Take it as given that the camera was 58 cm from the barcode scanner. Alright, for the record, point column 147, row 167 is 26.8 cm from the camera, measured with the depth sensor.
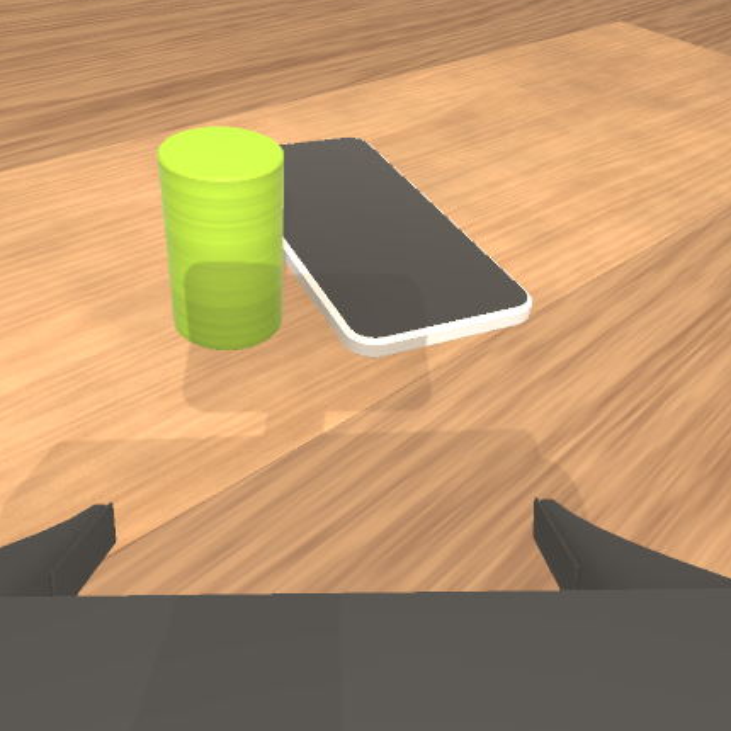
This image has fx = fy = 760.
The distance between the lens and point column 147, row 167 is 26.8 cm.
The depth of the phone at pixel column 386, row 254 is 22.4 cm.
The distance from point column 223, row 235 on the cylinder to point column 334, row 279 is 4.6 cm.
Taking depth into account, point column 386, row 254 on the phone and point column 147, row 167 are 10.1 cm apart.
